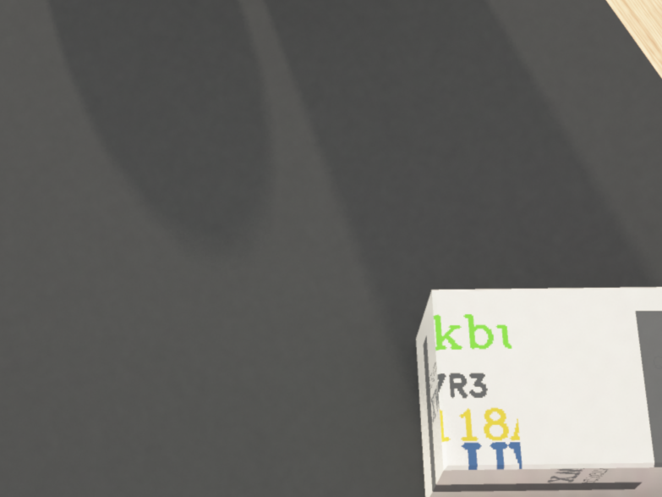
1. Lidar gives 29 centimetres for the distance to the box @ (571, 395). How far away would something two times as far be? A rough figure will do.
58 centimetres
